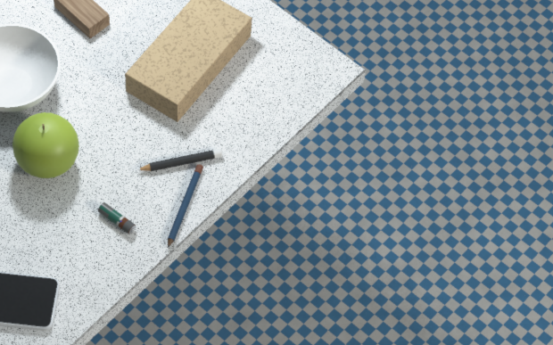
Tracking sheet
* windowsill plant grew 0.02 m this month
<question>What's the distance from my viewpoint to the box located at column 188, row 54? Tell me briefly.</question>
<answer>Depth: 2.01 m.</answer>
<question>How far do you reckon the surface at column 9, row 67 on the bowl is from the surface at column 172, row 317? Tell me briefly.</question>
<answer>approx 0.7 m</answer>
